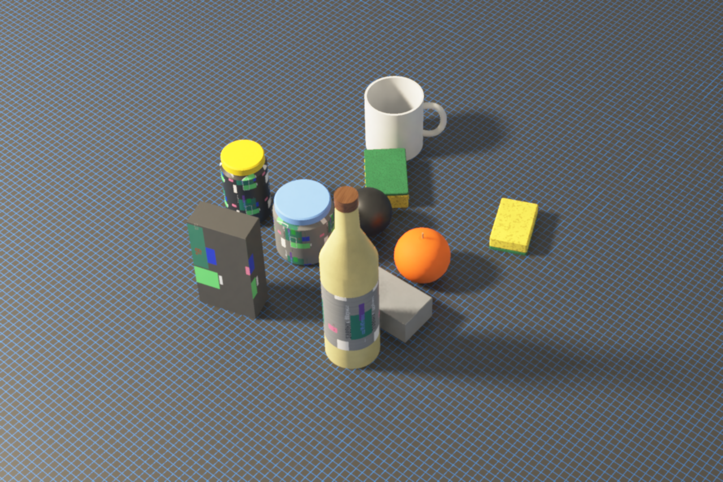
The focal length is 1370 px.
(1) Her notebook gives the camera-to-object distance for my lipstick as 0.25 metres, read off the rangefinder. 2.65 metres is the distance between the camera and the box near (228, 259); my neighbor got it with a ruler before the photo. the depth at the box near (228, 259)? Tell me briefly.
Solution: That's 2.65 metres.
